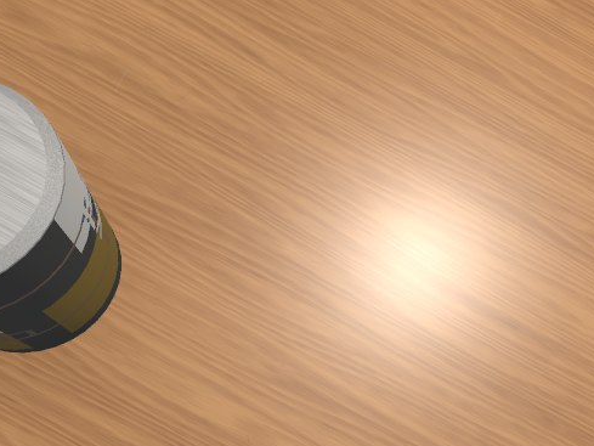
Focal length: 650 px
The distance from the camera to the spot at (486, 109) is 14.2 in.
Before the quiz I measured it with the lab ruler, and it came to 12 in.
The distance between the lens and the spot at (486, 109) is 12 in.
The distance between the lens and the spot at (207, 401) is 9.9 in.
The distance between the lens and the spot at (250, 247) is 10.8 in.
